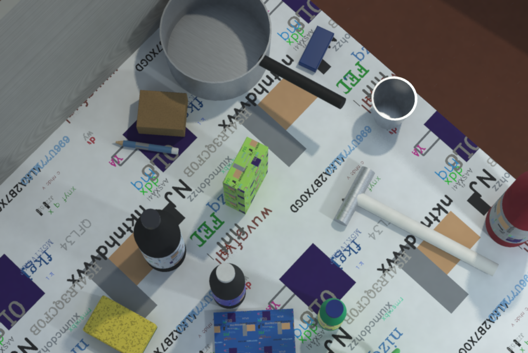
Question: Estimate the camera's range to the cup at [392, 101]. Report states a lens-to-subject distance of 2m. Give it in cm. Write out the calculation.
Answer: Distance from the camera = 200.0 cm (as stated)
No estimate is needed, so the answer is 200.0 cm.
